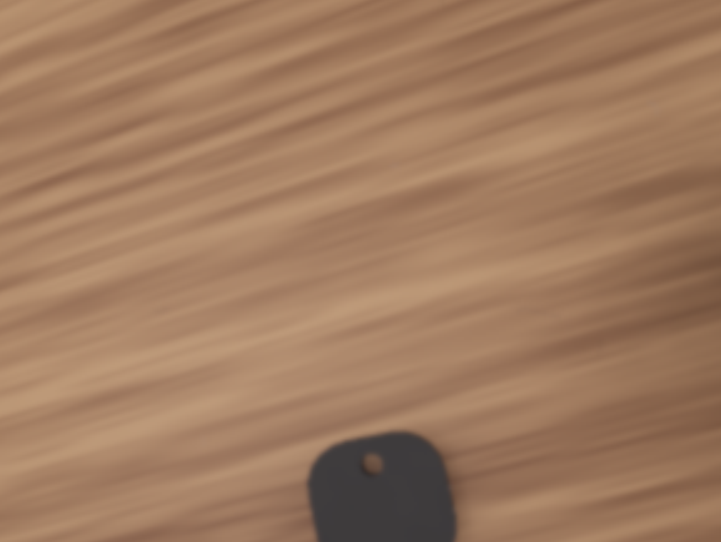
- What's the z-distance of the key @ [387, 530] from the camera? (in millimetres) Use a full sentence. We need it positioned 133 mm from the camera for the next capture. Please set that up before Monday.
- Relative to the camera, the key @ [387, 530] sits at a depth of 138 mm.
